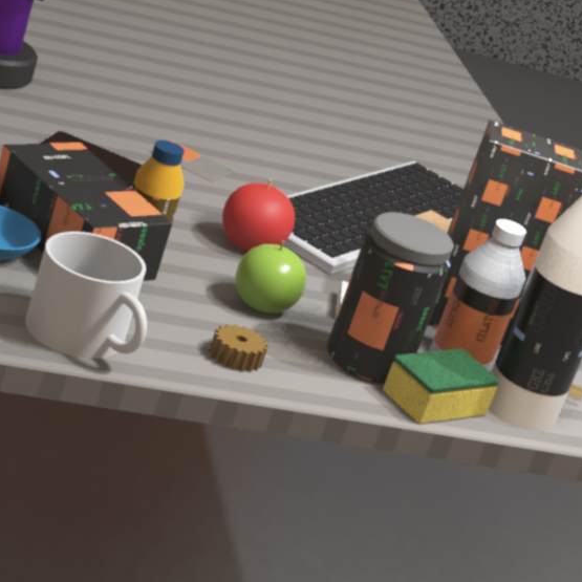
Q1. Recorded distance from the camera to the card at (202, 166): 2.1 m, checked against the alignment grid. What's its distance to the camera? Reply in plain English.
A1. 2.1 m.

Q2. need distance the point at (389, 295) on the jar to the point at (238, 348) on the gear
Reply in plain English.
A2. It comes to 0.15 m.

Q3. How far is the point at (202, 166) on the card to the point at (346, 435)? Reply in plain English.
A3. 0.52 m

